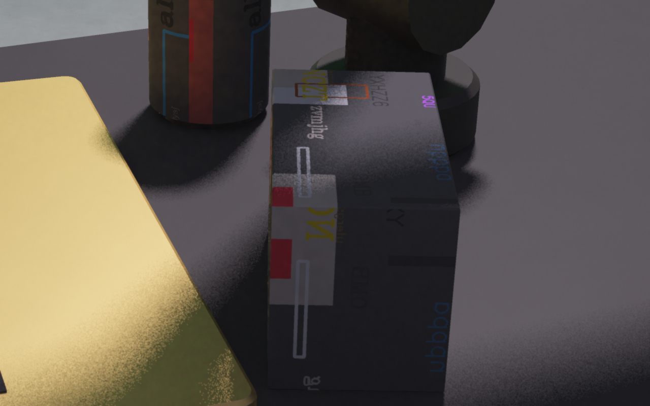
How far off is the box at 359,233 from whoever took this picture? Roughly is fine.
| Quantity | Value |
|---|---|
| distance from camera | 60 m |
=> It looks closer to 60 cm, so I'd double-check that 60 m.
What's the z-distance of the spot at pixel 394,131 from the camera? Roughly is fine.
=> 65 cm
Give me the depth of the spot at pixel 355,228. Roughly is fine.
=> 60 cm
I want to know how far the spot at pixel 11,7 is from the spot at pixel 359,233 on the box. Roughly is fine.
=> 300 cm
